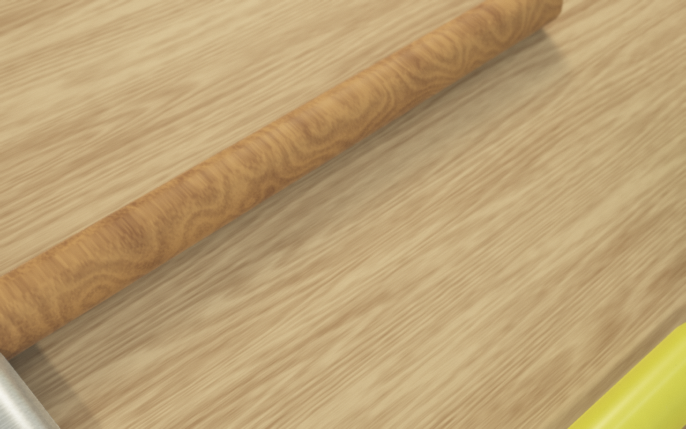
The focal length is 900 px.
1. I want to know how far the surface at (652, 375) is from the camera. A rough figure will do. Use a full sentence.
The surface at (652, 375) sits 0.31 meters from the camera.
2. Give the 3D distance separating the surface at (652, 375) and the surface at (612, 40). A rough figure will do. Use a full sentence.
The Euclidean distance from the surface at (652, 375) to the surface at (612, 40) measures 0.2 meters.
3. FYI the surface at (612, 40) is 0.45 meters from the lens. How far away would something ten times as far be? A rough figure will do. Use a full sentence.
Going by the figure you gave, it's 4.5 meters.
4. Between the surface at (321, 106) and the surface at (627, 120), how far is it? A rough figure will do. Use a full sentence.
The Euclidean distance from the surface at (627, 120) to the surface at (321, 106) measures 0.15 meters.
